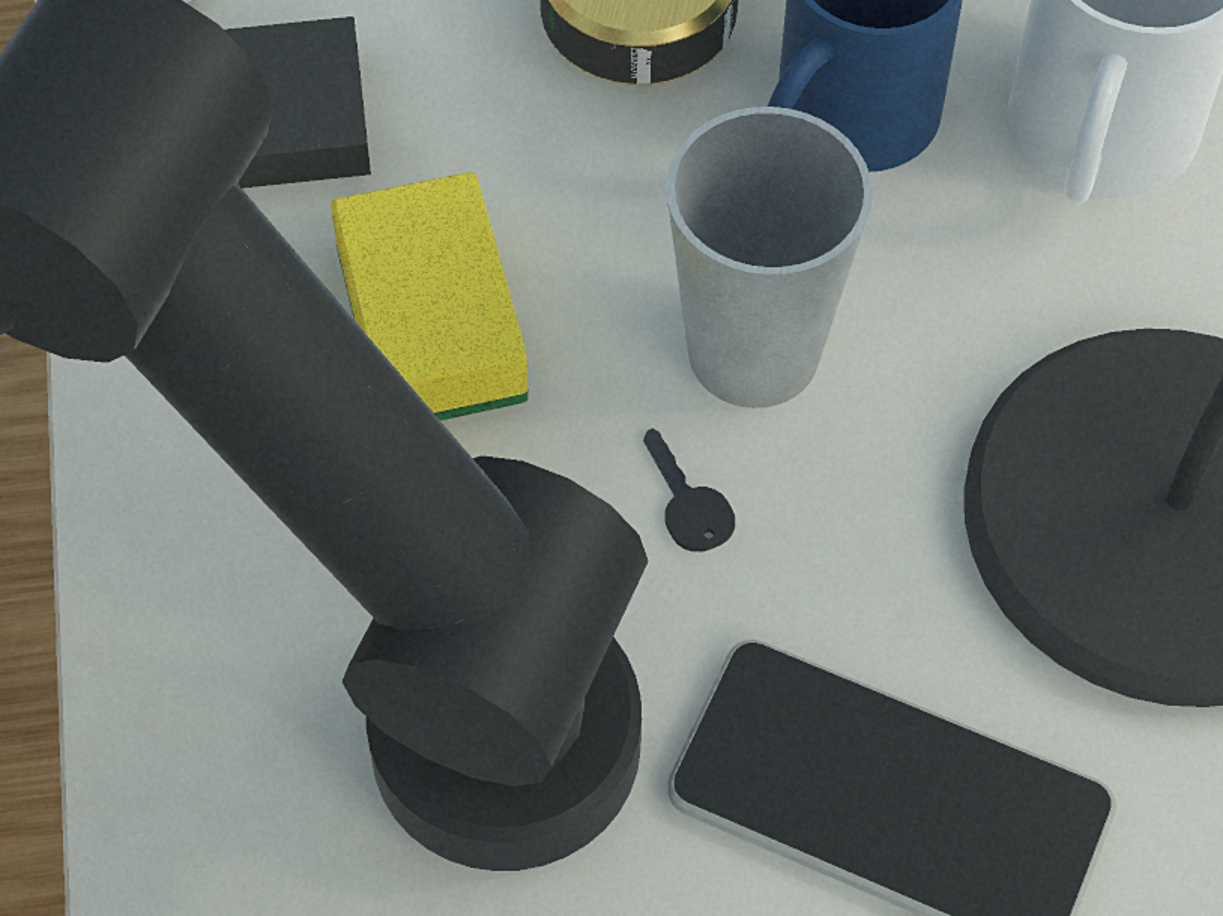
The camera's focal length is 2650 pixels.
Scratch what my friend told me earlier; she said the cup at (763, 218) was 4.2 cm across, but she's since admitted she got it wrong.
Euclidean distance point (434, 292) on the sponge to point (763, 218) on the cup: 13.1 cm
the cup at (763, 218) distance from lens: 102.7 cm
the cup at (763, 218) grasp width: 6.8 cm
